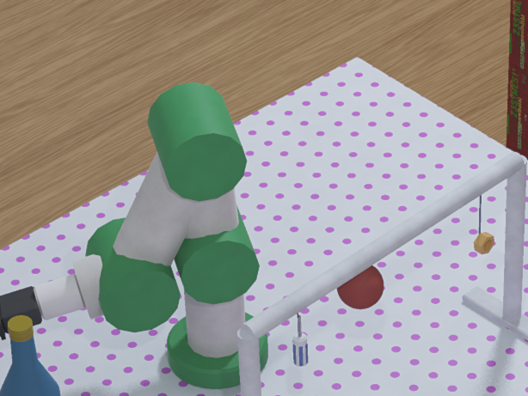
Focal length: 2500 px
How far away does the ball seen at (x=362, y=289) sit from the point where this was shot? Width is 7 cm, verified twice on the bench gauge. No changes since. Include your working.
Real size: about 7.0 cm (from the question)
Edge pixels: (345, 303), (382, 279)
Apparent size = sqrt((382 - 345)^2 + (303 - 279)^2) = 44 px
Depth = focal length * real size / apparent size = 2500 * 7.0 / 44 = 397.7 cm
